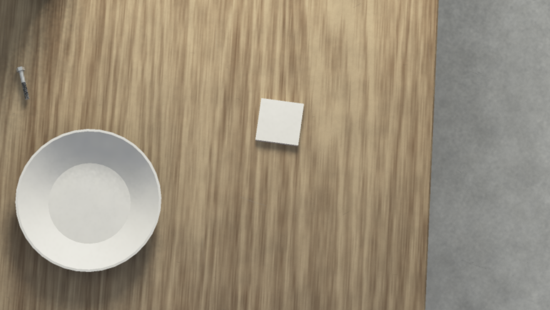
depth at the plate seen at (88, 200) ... 3.39 m.
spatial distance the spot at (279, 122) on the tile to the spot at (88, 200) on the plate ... 0.27 m.
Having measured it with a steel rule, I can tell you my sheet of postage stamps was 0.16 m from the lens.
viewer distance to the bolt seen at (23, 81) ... 3.42 m.
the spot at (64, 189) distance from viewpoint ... 3.39 m.
